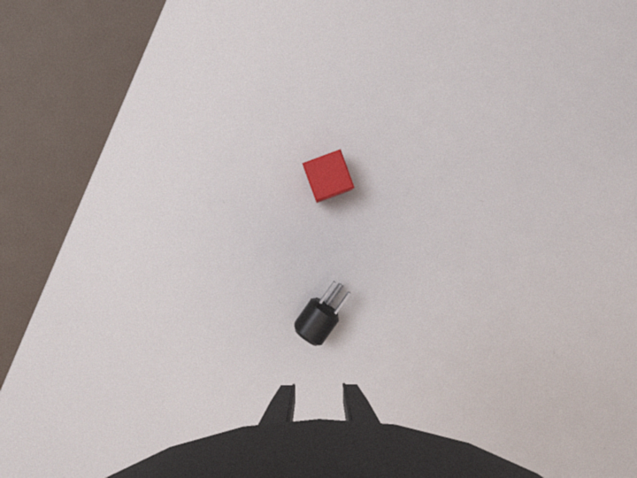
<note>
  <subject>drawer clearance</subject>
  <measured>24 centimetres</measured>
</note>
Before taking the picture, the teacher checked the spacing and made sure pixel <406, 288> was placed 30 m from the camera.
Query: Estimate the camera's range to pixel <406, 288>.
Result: I think there's been a mix-up: it looks like 30 centimetres, not 30 m.
